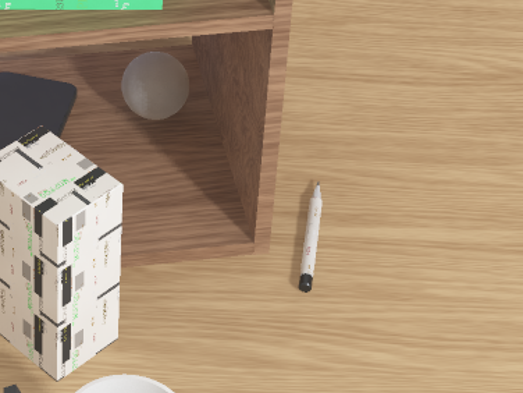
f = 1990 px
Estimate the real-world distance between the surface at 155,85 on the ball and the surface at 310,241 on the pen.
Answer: 0.18 m.
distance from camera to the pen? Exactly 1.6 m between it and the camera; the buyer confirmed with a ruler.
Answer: 1.6 m.
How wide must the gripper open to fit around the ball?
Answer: 0.06 m.
